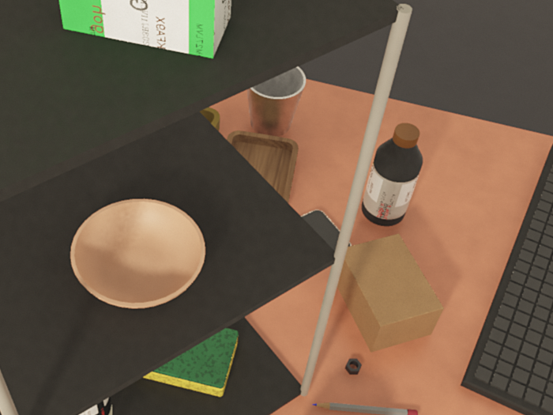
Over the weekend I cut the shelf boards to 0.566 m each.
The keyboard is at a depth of 0.929 m.
